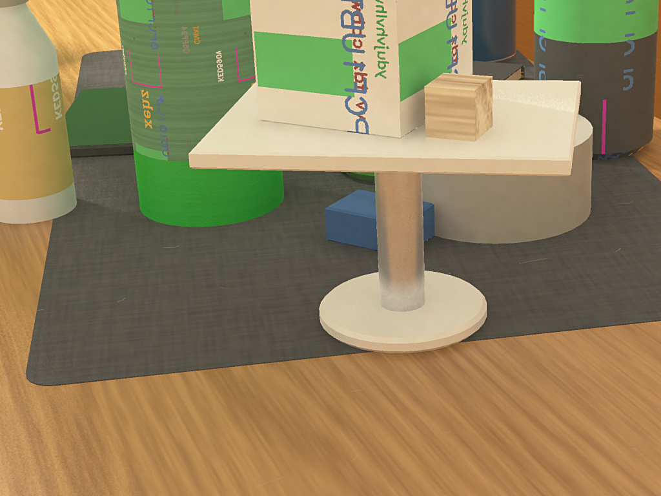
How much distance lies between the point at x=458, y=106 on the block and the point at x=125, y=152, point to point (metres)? about 0.388 m
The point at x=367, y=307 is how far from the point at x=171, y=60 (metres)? about 0.193 m
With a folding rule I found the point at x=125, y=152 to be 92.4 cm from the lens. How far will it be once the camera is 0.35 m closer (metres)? 0.574 m
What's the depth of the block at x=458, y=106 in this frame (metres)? about 0.575 m
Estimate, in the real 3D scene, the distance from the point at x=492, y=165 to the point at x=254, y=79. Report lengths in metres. about 0.25 m
